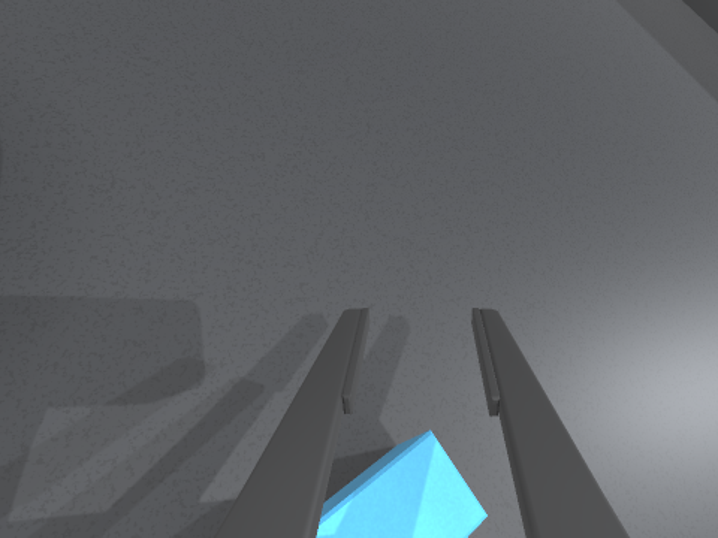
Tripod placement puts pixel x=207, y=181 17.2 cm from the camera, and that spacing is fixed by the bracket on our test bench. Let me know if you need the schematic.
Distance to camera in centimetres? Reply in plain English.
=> In camera coordinates, pixel x=207, y=181 has a depth of 17.2 cm.
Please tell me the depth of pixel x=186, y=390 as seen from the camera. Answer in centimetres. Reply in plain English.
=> Seen from the camera, pixel x=186, y=390 lies at a depth of 13.4 cm.
